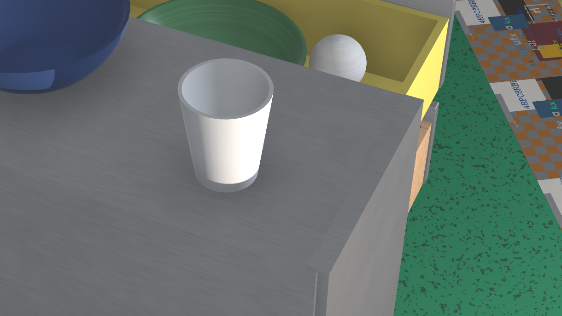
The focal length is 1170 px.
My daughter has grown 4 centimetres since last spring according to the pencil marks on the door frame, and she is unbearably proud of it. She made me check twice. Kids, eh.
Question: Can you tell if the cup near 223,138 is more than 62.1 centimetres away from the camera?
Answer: Yep

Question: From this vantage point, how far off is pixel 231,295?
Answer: 88.4 centimetres

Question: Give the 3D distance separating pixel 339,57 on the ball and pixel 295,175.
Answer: 25.9 centimetres

